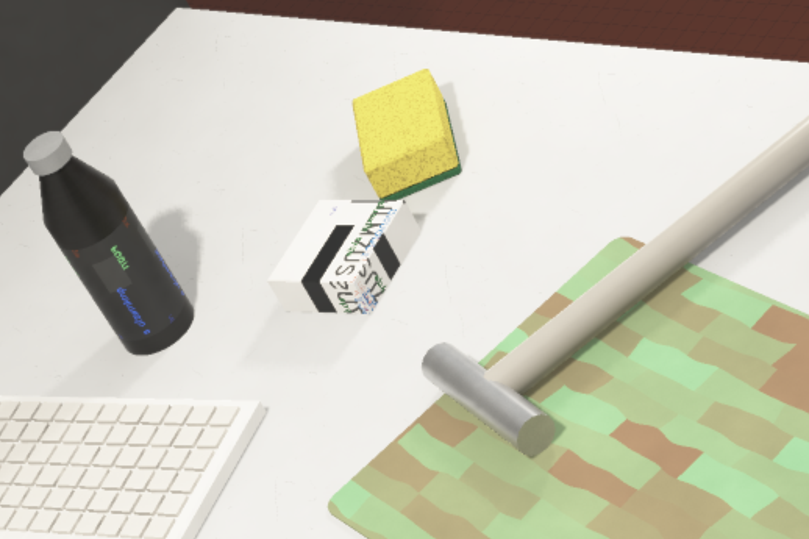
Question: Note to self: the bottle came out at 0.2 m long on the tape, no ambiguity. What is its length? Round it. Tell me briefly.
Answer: The true length of the bottle, not its pixel size, is 0.2 m.

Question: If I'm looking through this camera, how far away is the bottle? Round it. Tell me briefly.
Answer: Measured from the camera, the bottle is 1.9 m away.

